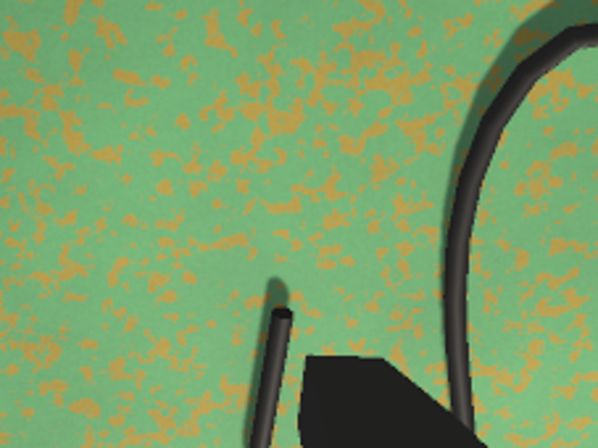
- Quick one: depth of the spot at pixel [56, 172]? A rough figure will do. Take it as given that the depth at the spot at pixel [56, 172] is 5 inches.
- 5 inches.
